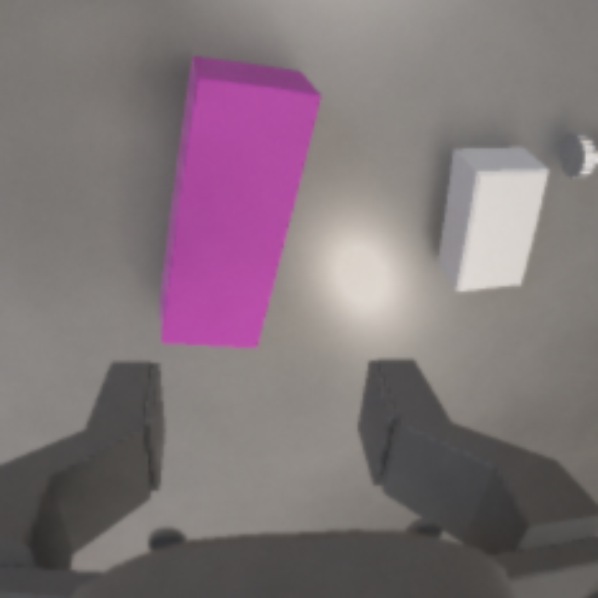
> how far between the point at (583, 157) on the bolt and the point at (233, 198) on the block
Approx. 14.7 centimetres
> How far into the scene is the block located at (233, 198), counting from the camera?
Approx. 18.7 centimetres
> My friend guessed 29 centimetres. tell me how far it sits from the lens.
Approx. 18.7 centimetres
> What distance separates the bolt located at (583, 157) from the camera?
Approx. 21.9 centimetres
